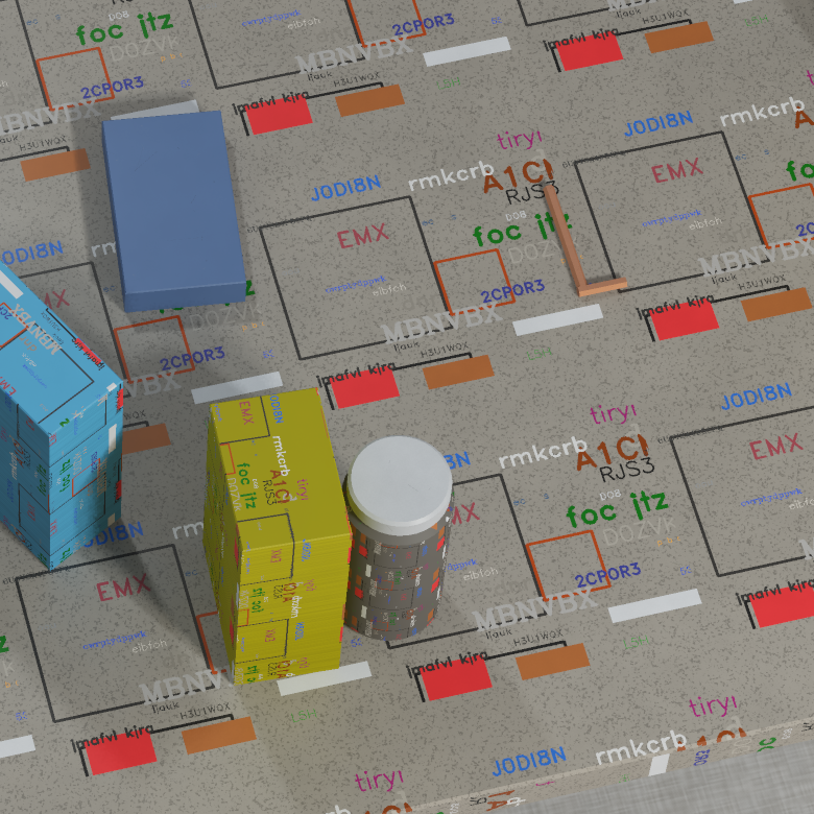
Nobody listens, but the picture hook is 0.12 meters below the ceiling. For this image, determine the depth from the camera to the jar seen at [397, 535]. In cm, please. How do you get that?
Actual span ≈ 5.7 cm
Opposite edges: (352, 537), (449, 537)
Span in the image = 449 - 352 = 97 px
Focal length ≈ 5040 px
Depth = focal length * actual span / span in the image = 5040 * 5.7 / 97 = 296.2 cm
